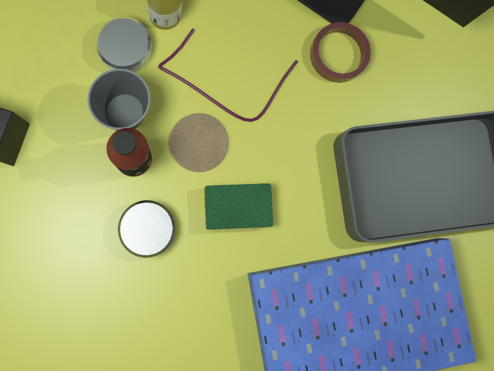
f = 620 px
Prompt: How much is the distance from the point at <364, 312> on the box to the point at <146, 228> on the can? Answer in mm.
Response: 344 millimetres

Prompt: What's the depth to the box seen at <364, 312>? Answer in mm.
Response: 912 millimetres

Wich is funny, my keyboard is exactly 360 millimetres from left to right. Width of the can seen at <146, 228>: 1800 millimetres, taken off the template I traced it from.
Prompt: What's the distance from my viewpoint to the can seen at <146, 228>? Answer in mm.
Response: 922 millimetres

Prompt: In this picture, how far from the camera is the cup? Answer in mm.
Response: 980 millimetres

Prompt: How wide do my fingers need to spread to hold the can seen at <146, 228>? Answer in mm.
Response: Roughly 84 millimetres. The 1800 millimetres figure must have the wrong number or unit.

